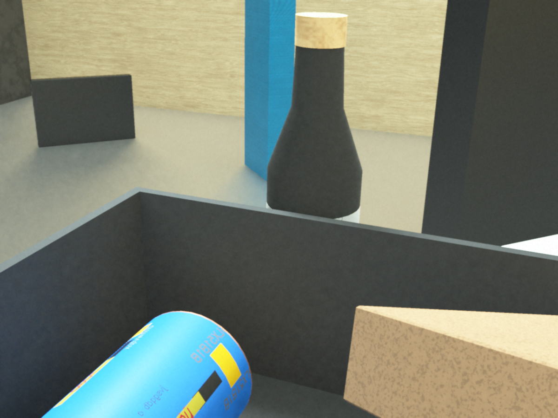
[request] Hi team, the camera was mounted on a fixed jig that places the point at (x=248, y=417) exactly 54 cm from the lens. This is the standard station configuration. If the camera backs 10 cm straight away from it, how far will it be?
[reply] 64 cm.
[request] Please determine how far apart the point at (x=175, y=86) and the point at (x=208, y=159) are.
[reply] 147.9 cm.
